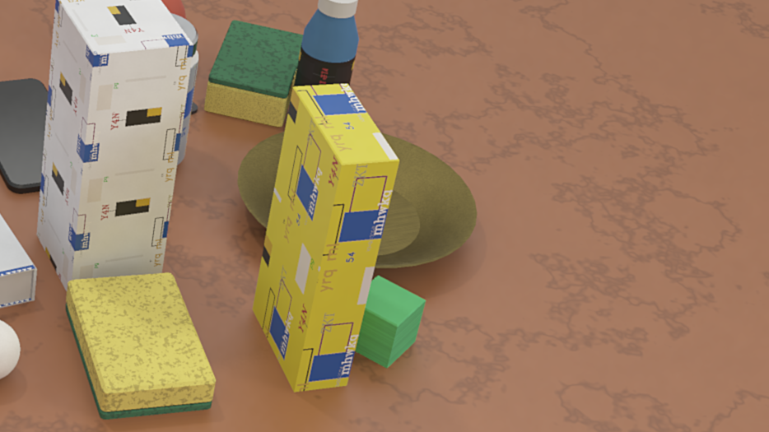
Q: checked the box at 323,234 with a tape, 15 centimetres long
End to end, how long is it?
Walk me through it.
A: True size ≈ 15.0 cm (your figure)
Answer: 15.0 cm
